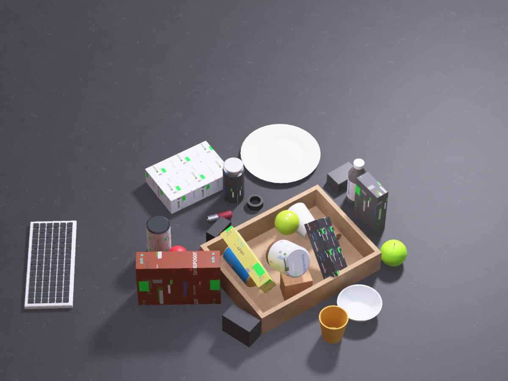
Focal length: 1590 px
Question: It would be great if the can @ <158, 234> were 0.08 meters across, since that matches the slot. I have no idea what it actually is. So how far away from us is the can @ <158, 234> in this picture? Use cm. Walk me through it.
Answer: True size ≈ 6.4 cm
Edges: (147, 234), (170, 233)
Size in the image = √((170 − 147)² + (234 − 233)²) = 23 px
Depth = focal length × true size ÷ size in the image = 1590 × 6.4 ÷ 23 = 442.4 cm
